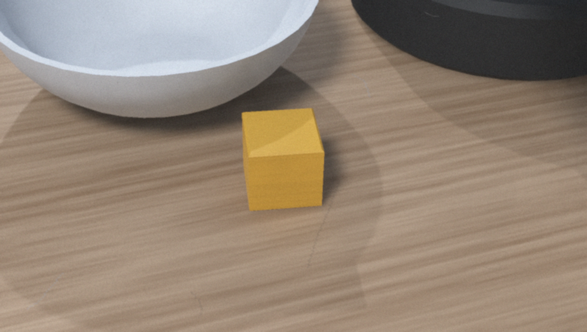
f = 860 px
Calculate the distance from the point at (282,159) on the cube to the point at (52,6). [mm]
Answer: 143 mm
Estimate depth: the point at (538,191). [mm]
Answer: 302 mm
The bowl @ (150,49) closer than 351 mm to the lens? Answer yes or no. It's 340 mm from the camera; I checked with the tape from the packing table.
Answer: Yes
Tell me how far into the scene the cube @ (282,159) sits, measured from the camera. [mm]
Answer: 260 mm
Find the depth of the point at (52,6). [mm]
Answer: 338 mm
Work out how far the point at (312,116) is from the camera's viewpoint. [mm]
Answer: 274 mm
